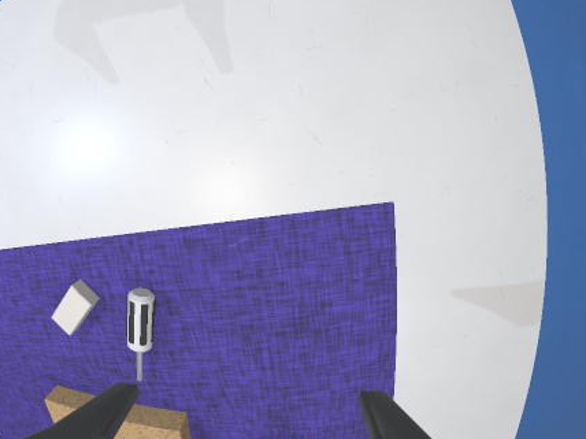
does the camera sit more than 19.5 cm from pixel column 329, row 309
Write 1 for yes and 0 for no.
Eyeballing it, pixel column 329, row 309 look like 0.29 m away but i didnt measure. 1.
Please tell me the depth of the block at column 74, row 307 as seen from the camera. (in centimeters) ~24.1 cm.
